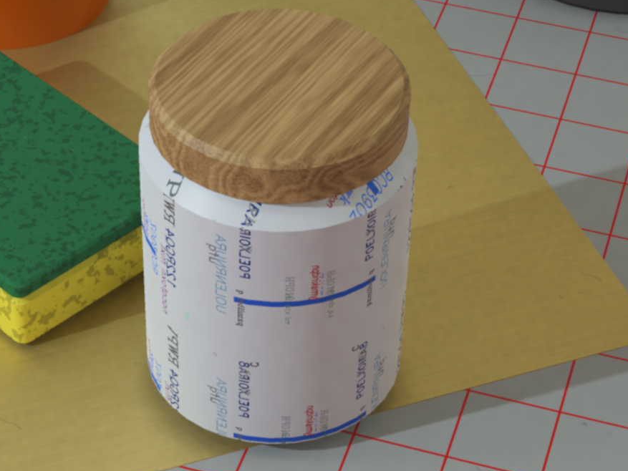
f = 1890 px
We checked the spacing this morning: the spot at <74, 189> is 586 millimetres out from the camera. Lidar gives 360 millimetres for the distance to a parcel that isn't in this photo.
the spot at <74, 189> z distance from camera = 586 millimetres
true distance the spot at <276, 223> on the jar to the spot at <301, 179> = 15 millimetres
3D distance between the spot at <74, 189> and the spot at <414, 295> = 111 millimetres
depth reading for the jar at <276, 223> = 483 millimetres
